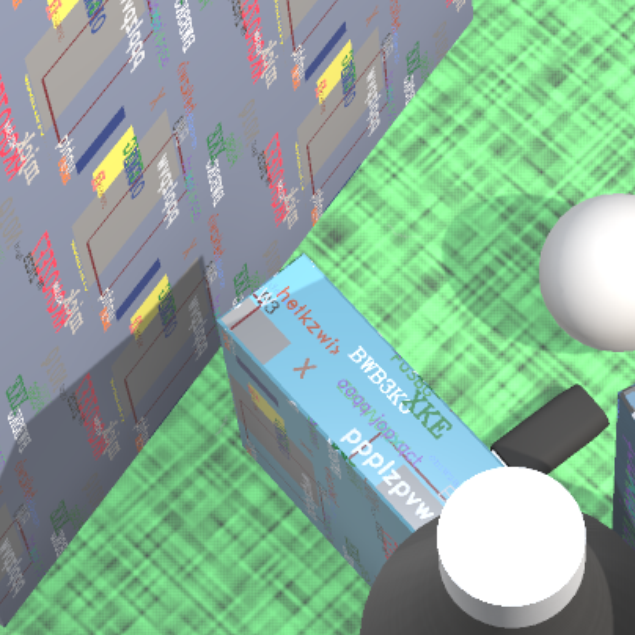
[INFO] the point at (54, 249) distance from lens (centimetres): 82
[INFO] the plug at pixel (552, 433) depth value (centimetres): 93
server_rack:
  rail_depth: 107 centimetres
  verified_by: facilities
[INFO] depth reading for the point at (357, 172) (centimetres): 98
